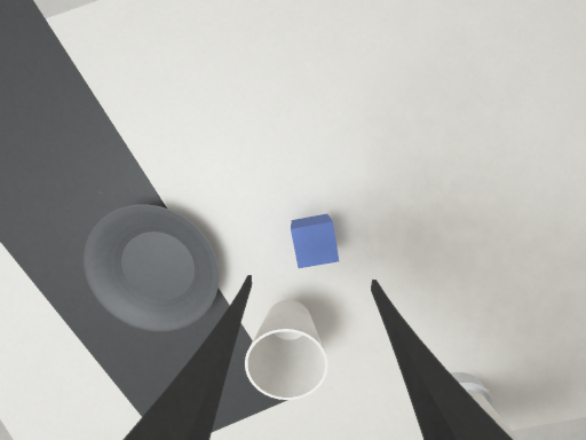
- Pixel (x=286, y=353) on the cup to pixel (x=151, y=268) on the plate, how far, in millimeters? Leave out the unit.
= 216
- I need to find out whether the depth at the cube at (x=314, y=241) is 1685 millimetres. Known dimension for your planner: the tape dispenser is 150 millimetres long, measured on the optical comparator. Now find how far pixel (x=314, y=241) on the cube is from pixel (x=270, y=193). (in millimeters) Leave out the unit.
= 86
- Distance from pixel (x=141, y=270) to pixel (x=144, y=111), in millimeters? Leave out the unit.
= 204
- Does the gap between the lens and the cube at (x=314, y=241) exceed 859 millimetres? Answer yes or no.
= No.
